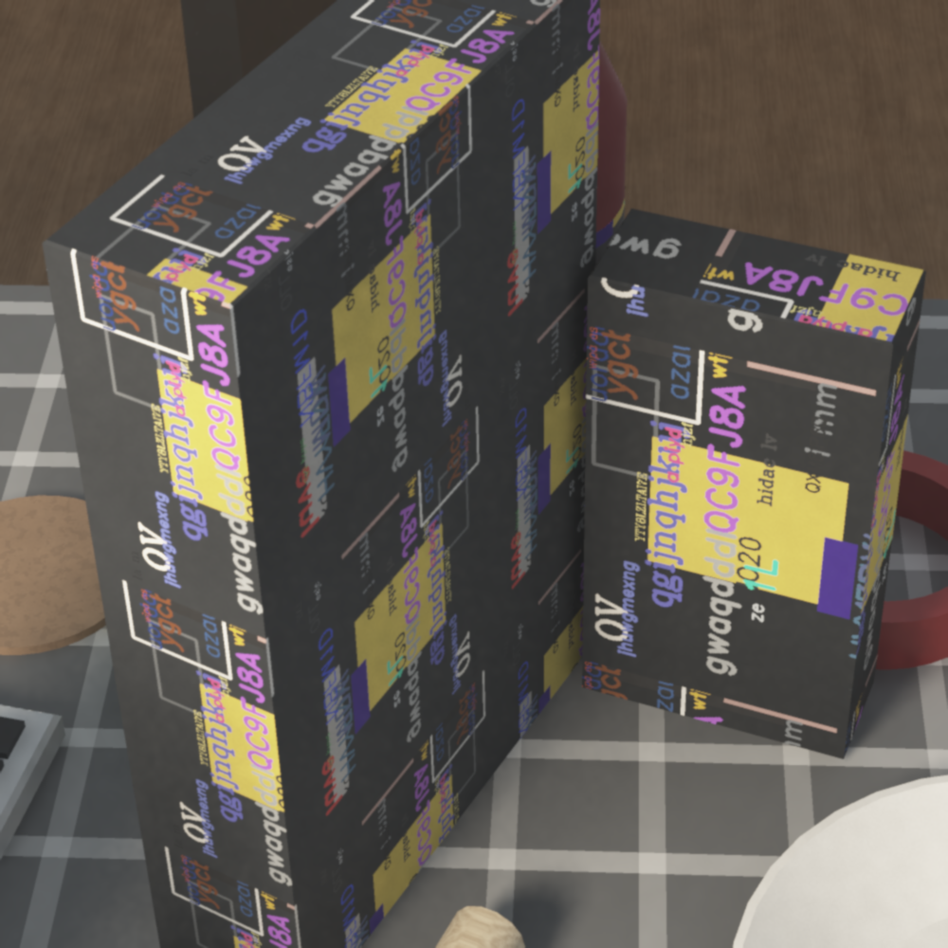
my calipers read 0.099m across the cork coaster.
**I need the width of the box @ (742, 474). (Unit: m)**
Approx. 0.1m

